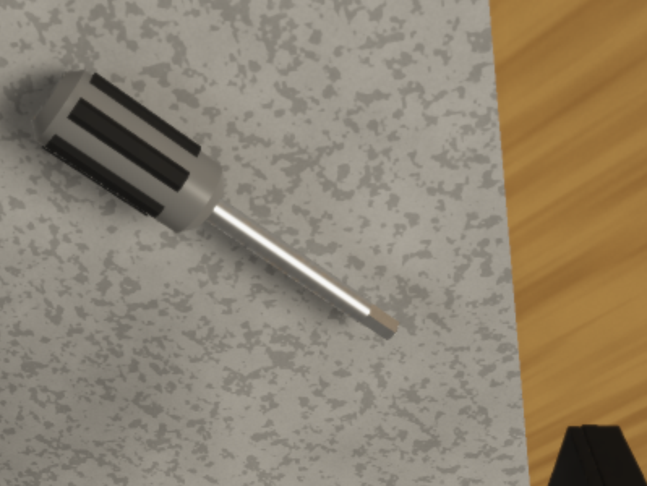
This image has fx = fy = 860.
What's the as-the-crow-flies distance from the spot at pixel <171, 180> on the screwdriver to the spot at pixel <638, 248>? Approx. 12cm.
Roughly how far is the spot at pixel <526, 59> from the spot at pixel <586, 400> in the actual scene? Approx. 11.1cm.
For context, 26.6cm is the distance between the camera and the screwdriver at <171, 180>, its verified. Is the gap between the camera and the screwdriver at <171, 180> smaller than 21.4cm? Nope.
